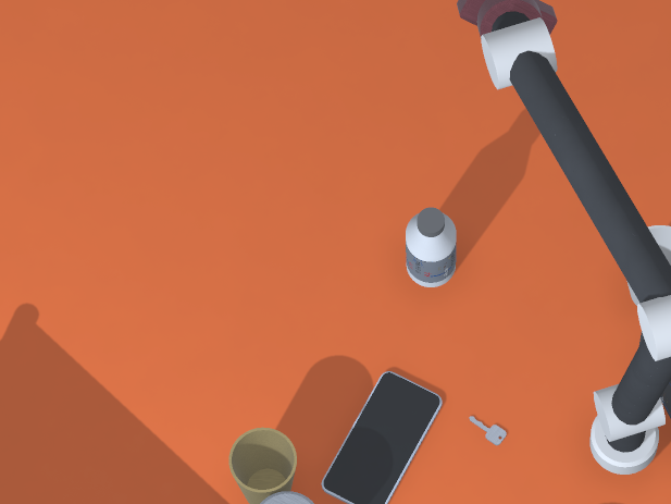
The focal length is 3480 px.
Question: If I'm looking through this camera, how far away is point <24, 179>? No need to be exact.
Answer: 13 feet.

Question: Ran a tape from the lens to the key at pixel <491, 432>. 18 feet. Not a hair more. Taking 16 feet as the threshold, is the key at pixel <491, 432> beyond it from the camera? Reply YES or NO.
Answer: YES.

